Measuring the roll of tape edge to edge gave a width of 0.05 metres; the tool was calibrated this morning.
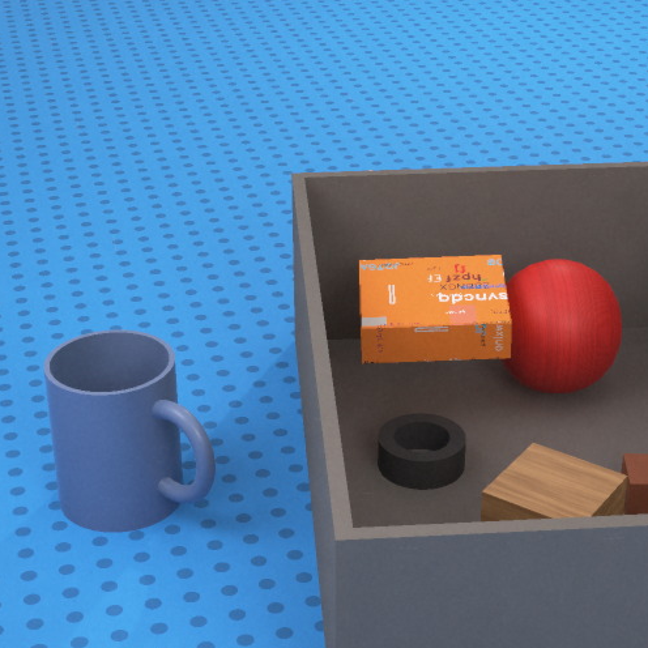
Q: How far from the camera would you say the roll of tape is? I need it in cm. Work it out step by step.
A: Physical size ~ 5.0 cm (given)
Edge pixels: (378, 451), (464, 451)
Size in the image = 464 - 378 = 86 px
Focal length ~ 1440 px
Distance = focal length * physical size / size in the image = 1440 * 5.0 / 86 = 83.7 cm
